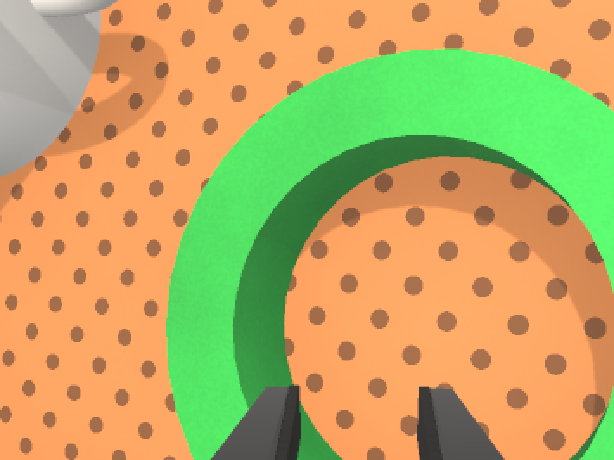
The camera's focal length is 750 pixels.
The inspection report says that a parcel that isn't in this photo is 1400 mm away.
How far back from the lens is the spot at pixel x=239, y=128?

around 190 mm

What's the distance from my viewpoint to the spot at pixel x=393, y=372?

around 168 mm

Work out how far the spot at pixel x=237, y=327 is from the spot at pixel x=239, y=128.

around 55 mm

